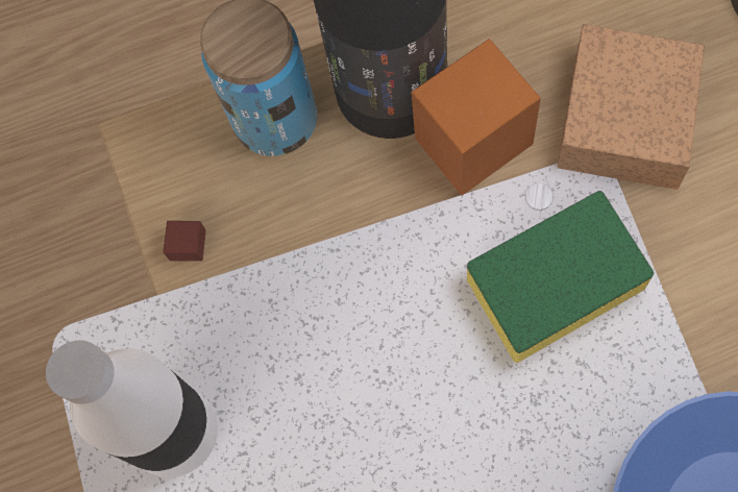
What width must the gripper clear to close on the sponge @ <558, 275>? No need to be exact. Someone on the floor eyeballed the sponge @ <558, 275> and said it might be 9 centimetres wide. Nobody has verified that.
8 centimetres.
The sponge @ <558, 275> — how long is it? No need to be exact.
12 centimetres.
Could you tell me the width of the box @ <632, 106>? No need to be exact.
9 centimetres.
